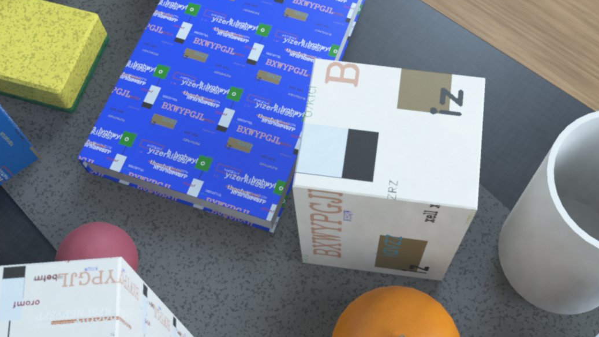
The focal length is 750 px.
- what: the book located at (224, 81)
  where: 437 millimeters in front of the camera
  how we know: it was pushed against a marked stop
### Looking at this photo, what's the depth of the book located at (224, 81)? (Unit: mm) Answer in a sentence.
It's 437 millimeters.

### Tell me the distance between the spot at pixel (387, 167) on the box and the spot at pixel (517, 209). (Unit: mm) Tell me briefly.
Straight line: 97 millimeters.

